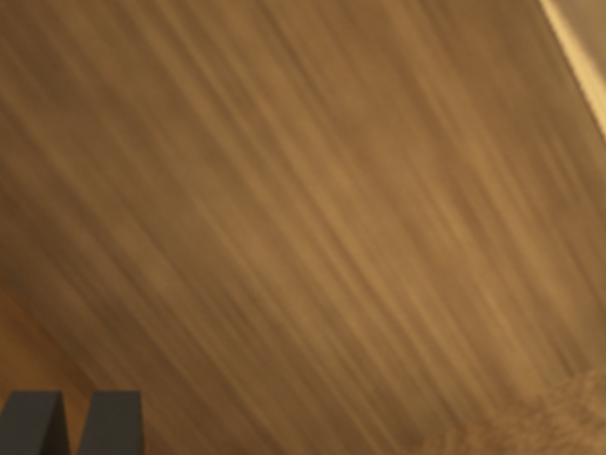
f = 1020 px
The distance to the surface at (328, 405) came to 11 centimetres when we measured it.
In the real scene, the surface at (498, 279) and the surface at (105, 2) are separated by 5 centimetres, point to point.
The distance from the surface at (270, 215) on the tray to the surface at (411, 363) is 2 centimetres.
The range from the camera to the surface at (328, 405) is 11 centimetres.
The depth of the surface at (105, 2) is 9 centimetres.
